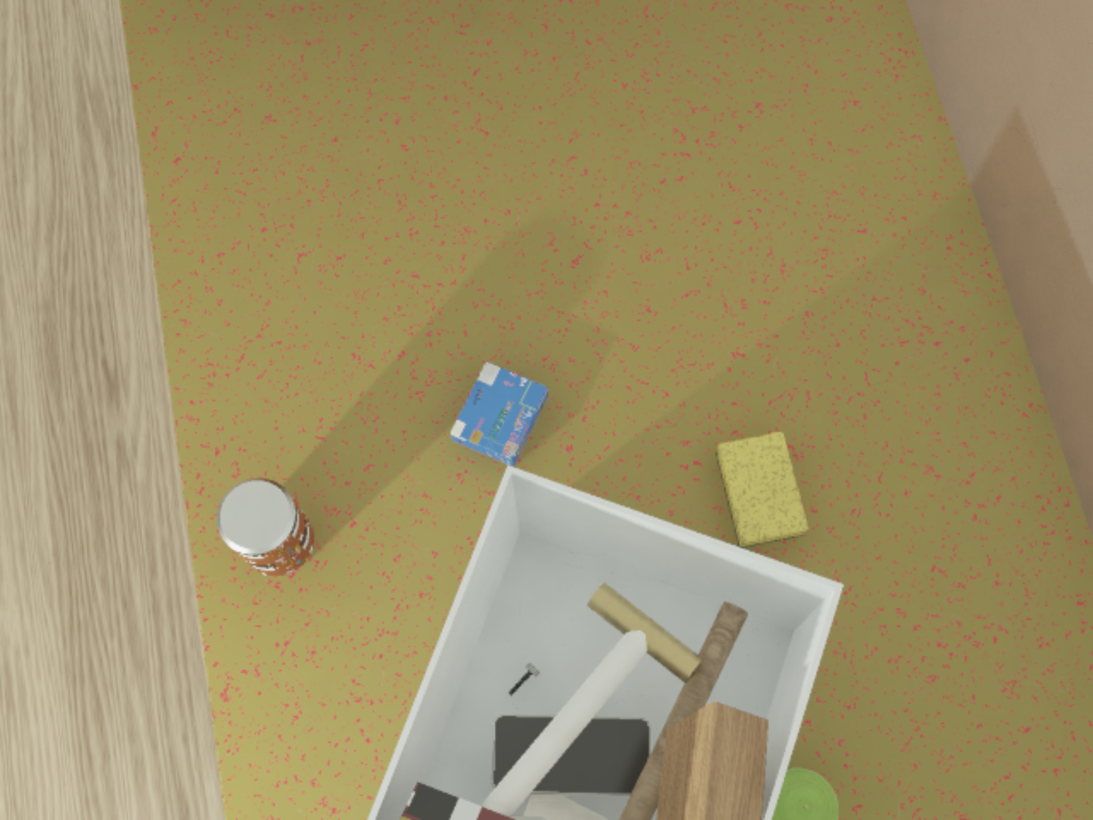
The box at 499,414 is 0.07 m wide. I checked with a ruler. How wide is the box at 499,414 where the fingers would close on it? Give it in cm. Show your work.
Actual span = 7.0 cm (from the question)
No estimate is needed, so the answer is 7.0 cm.
